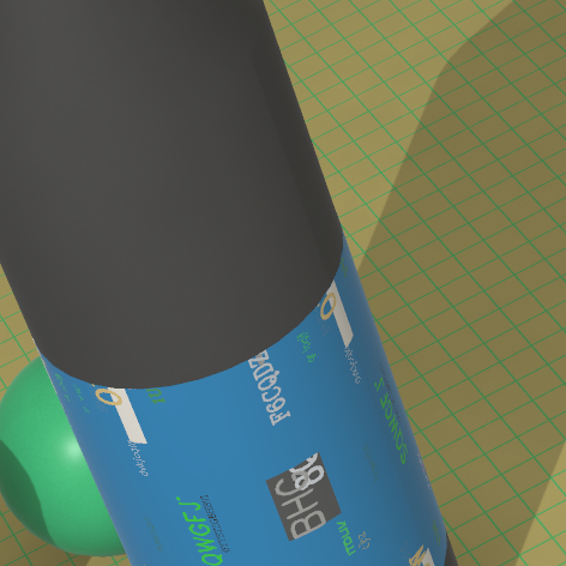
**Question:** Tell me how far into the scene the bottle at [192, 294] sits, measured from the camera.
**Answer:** Around 84.5 centimeters

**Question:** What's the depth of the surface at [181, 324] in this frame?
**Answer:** Around 85.1 centimeters

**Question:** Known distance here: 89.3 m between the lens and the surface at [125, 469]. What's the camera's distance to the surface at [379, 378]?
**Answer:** Around 90.7 centimeters

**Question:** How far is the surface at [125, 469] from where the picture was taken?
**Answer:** About 89.3 centimeters, going by the photo. Is 89.3 m a typo?

